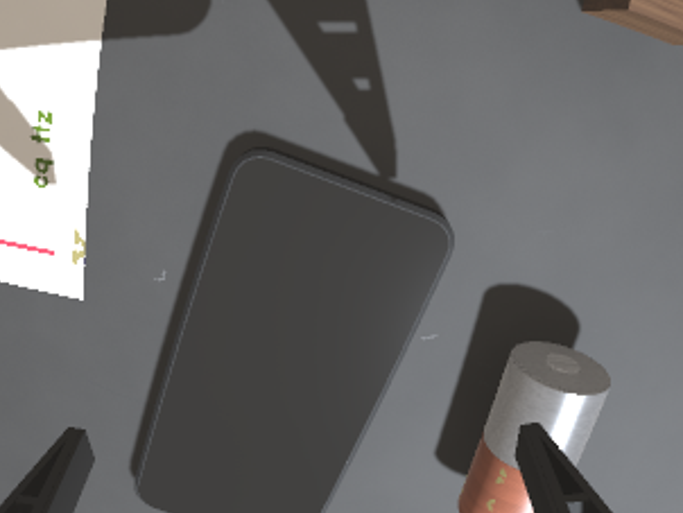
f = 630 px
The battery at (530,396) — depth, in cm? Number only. 17.4
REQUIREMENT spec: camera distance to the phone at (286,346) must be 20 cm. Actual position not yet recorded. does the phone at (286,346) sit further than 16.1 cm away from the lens Yep.
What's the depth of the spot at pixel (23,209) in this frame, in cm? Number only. 18.3
